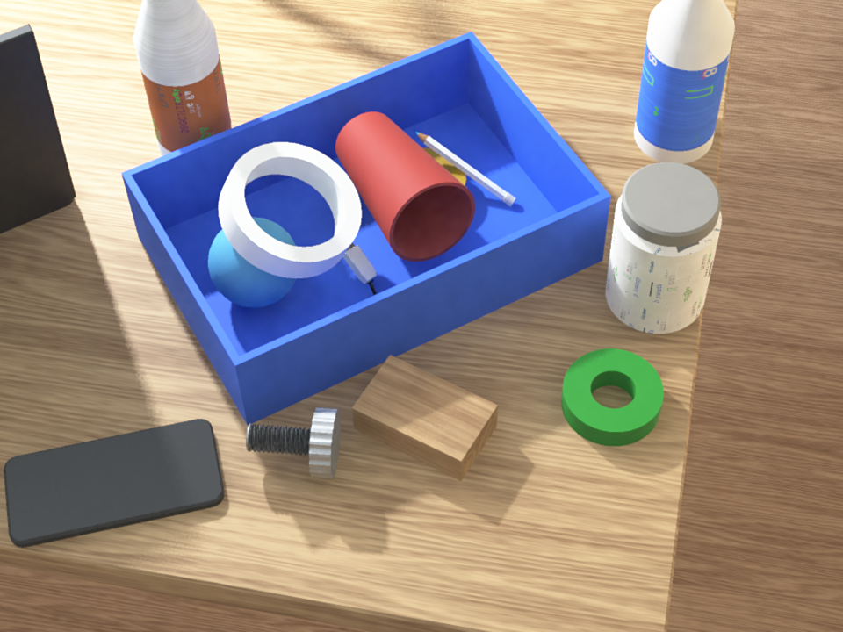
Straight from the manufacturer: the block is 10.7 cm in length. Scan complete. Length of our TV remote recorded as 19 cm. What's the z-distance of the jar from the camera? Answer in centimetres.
About 121.1 cm.
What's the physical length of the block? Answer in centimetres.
10.7 cm.
